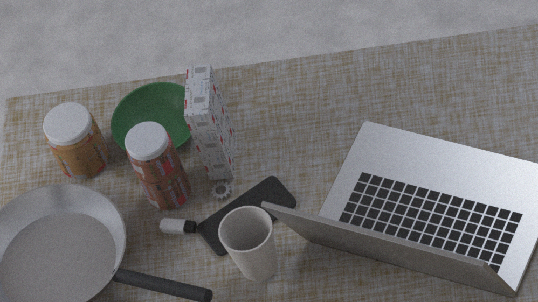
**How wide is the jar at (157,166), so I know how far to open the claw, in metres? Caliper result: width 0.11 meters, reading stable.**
0.11 meters

